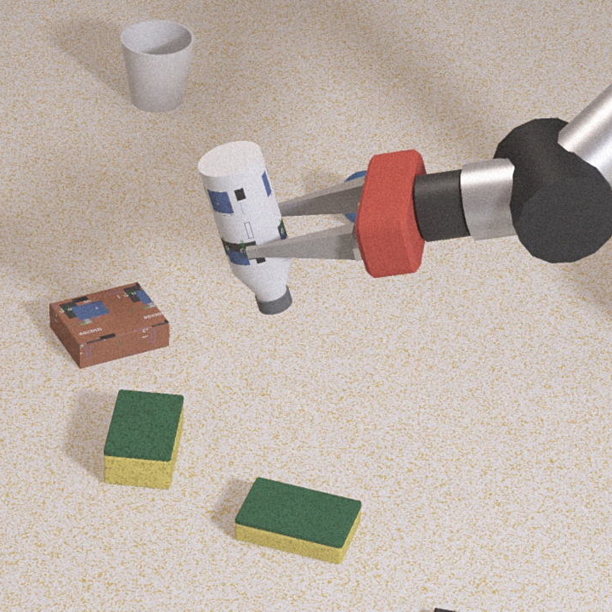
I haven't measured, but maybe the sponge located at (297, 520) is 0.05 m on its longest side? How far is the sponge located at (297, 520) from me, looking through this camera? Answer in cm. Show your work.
Physical span ≈ 9.9 cm
Edge pixels: (241, 506), (354, 533)
Span in the image = √((354 - 241)² + (533 - 506)²) = 116 px
Focal length ≈ 2530 px
Depth = focal length × physical span / span in the image = 2530 × 9.9 / 116 = 215.9 cm
